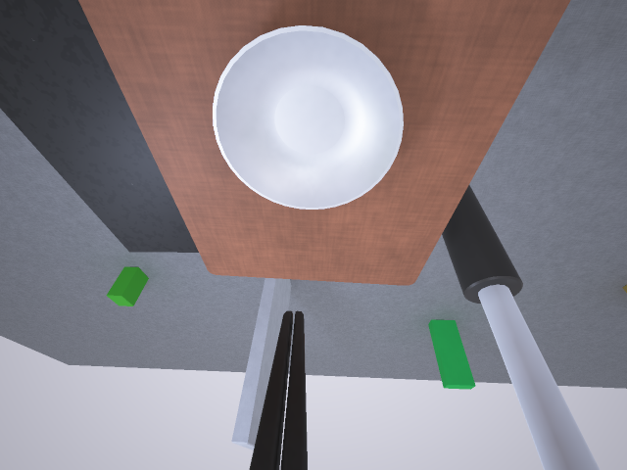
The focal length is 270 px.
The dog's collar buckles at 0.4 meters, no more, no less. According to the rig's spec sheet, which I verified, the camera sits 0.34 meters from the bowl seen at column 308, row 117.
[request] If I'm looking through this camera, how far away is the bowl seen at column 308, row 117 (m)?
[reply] 0.34
